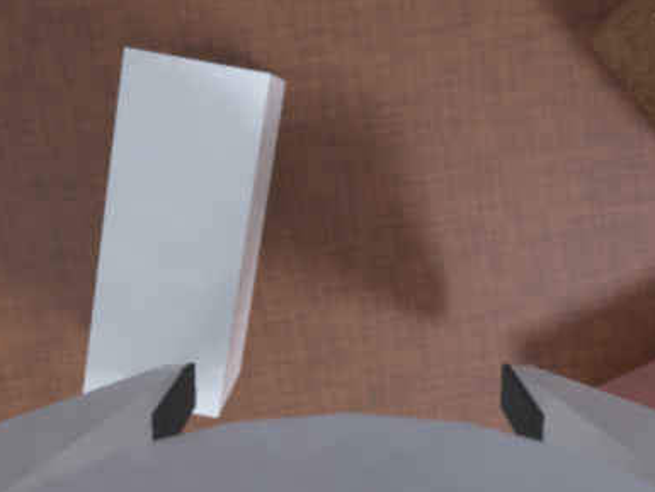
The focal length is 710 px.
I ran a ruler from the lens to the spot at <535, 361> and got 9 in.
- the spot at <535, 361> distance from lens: 9 in
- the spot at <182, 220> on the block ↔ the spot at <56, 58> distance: 3 in
